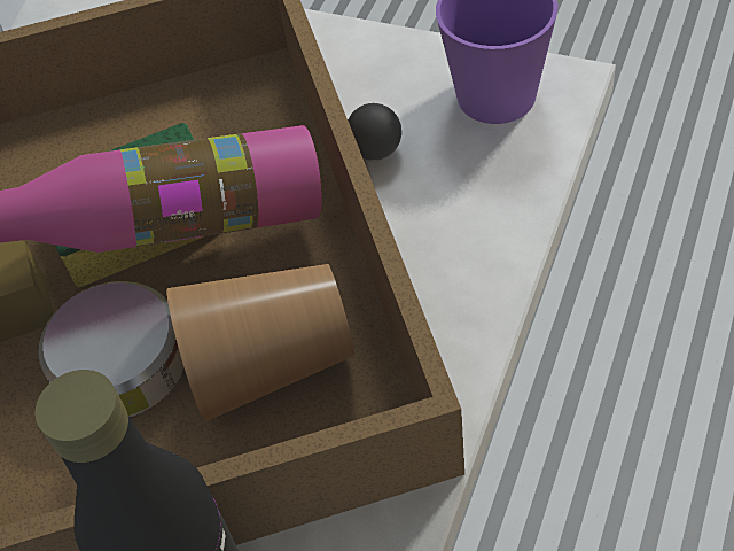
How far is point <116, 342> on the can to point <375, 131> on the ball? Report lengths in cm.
22.7 centimetres
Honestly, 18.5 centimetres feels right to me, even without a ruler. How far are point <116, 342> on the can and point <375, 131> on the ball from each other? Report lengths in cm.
22.7 centimetres
